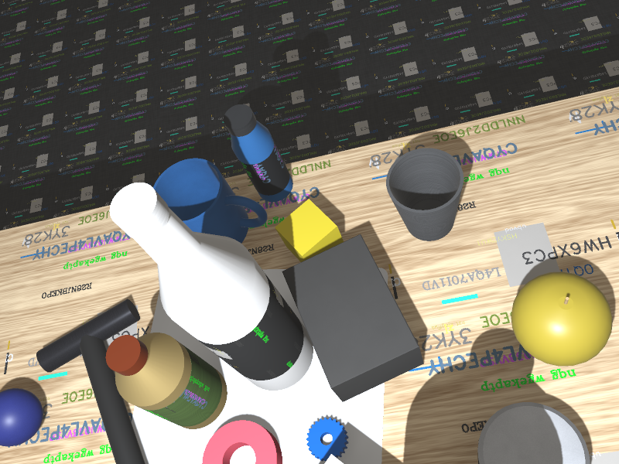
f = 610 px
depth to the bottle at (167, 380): 20 inches
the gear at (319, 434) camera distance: 22.1 inches
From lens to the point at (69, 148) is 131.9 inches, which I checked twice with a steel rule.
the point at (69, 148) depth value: 131.9 inches
